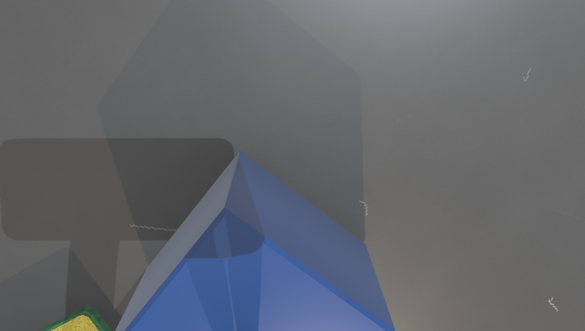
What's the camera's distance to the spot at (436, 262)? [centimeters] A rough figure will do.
About 22 centimeters from the camera.

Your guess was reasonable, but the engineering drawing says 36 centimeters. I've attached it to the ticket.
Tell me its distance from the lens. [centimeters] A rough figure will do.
36 centimeters.

